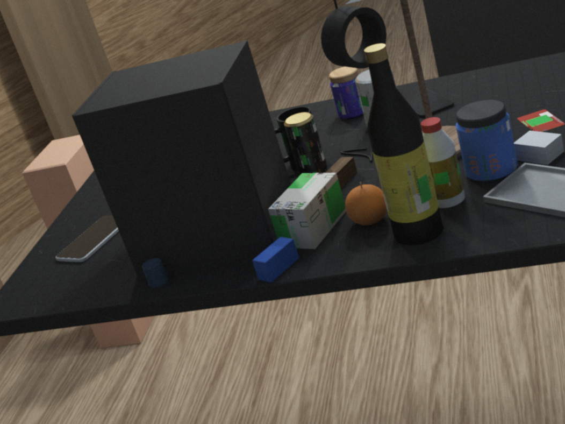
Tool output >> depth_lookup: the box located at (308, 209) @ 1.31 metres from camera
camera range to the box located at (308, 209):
1.31 metres.
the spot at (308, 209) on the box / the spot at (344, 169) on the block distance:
0.2 metres.
